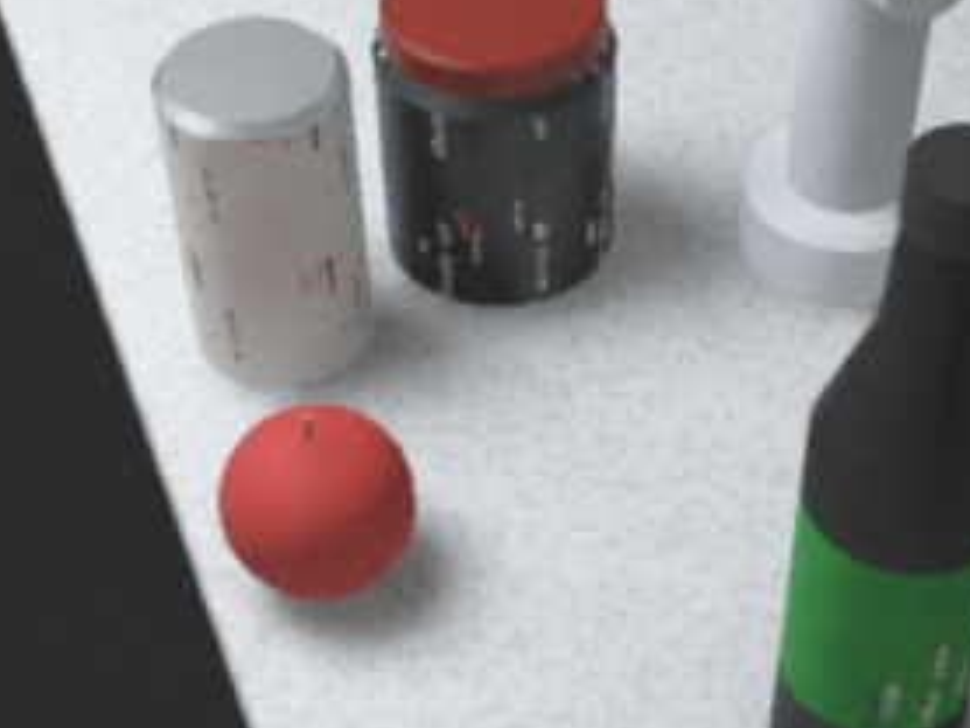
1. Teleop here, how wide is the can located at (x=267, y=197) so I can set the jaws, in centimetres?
My estimate is 6.3 cm.
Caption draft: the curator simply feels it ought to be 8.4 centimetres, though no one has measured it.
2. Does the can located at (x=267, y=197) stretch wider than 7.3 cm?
No
